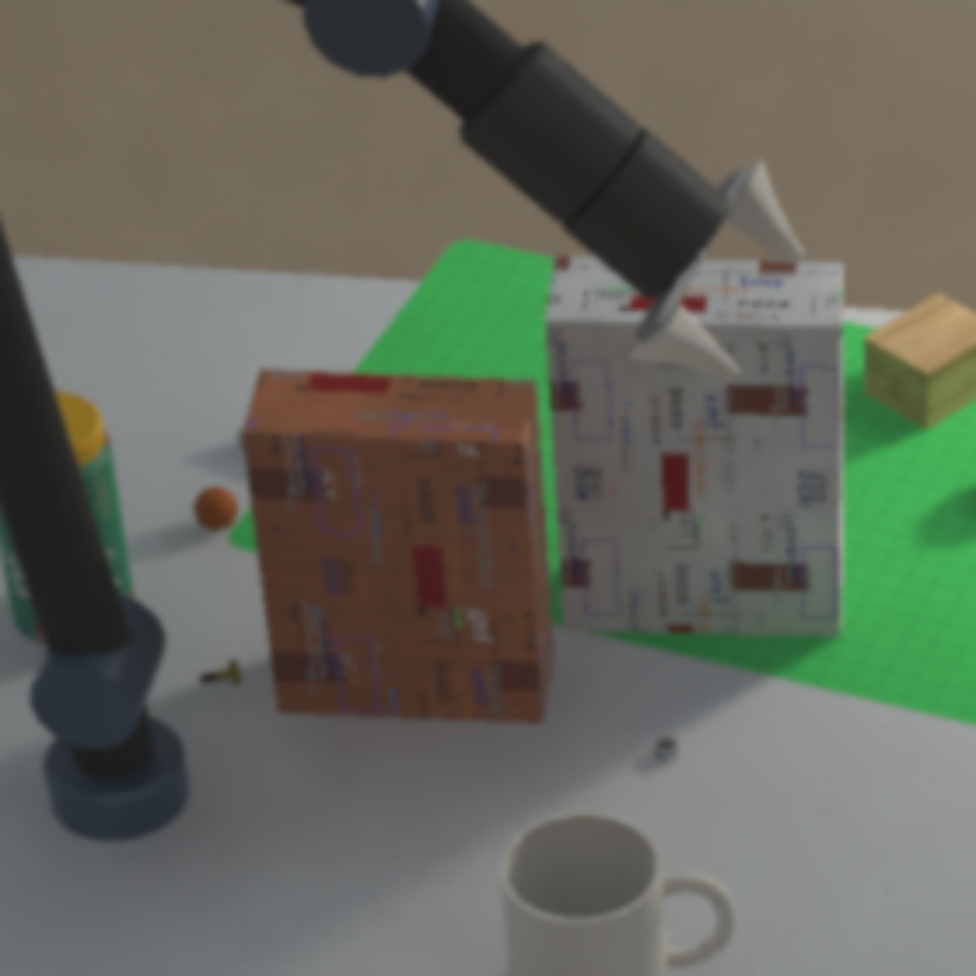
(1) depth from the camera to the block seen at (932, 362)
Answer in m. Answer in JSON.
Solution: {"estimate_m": 2.4}
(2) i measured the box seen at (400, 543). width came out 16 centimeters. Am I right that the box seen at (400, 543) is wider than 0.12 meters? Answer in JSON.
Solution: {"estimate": true}
